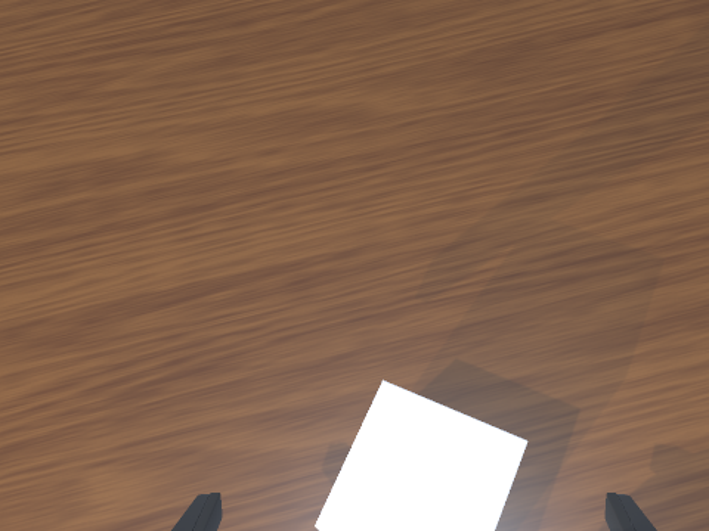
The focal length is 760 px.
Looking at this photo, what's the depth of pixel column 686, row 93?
Maybe 24.7 centimetres.
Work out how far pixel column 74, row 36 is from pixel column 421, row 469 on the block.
Roughly 20.7 centimetres in a straight line.
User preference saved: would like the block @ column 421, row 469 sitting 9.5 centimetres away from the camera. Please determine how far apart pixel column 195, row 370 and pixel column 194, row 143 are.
My estimate is 7.9 centimetres.
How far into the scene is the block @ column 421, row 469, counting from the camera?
I'd estimate 16.6 centimetres.
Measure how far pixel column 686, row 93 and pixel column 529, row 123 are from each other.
About 5.3 centimetres, straight-line.
